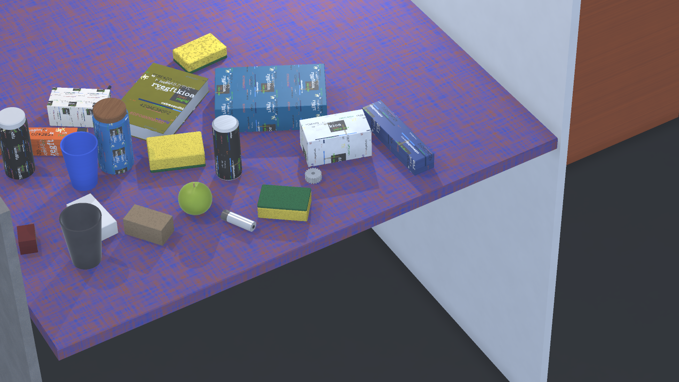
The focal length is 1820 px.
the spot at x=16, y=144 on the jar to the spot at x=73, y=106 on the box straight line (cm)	20
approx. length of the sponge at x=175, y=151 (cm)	11
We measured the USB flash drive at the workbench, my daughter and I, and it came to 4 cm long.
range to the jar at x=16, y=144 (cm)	360
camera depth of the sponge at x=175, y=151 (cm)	368
